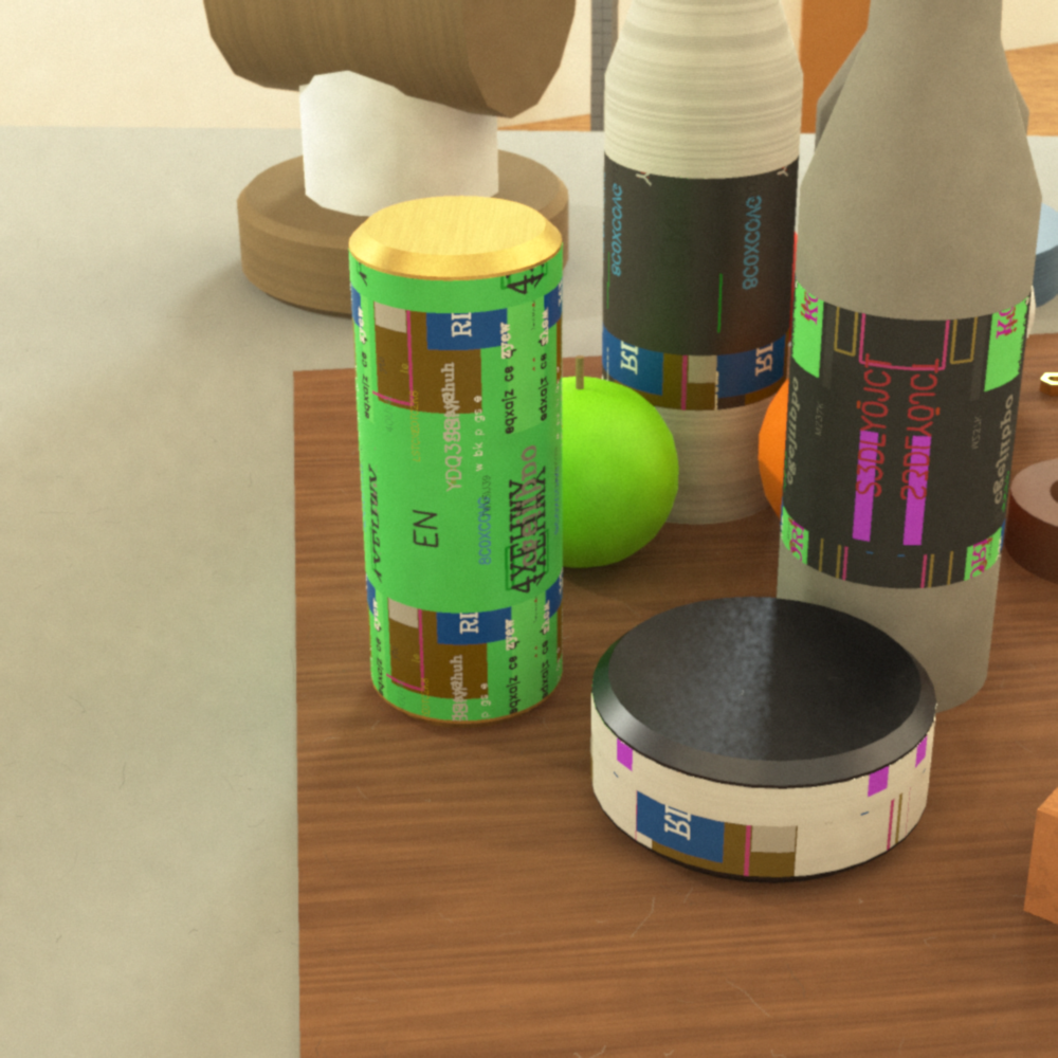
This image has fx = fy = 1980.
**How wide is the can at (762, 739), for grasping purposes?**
Around 8.2 cm

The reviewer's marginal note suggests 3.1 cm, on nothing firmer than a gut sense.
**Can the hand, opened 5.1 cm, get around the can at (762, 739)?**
Nope

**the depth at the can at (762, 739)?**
Around 46.4 cm

